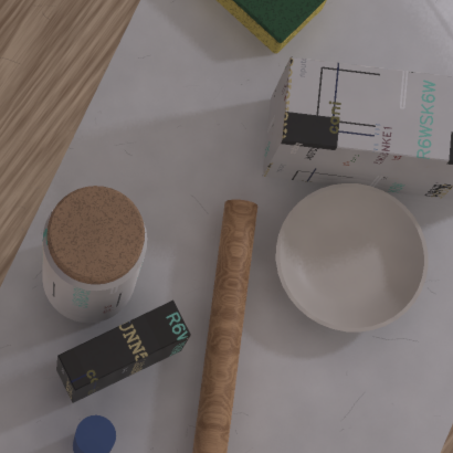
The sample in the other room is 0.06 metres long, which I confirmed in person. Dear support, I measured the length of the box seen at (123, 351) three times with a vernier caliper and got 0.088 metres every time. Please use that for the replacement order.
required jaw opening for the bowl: 0.104 metres
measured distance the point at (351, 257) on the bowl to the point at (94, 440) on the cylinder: 0.24 metres
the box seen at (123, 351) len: 0.088 metres
